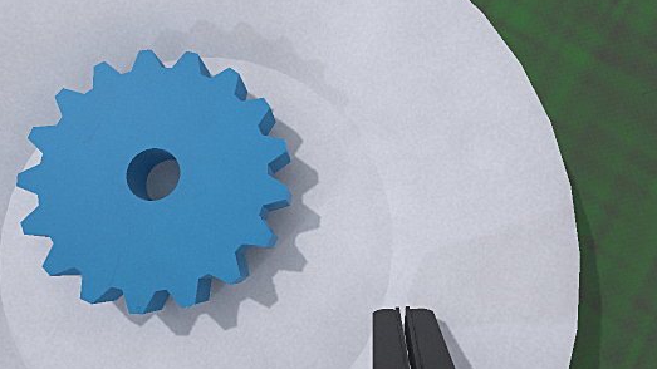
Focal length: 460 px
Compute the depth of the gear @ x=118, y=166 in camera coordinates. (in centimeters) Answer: It's roughly 9.4 cm from the lens.
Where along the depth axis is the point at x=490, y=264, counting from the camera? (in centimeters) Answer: The camera is 9.1 cm from the point at x=490, y=264.
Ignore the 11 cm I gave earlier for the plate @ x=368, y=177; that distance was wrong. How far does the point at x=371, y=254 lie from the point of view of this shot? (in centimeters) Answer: Roughly 10 cm.
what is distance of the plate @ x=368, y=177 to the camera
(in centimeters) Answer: It's roughly 10.3 cm from the lens.
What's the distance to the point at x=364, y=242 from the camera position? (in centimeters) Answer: Roughly 10.1 cm.
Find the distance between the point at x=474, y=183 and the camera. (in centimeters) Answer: It's 9.4 cm away.
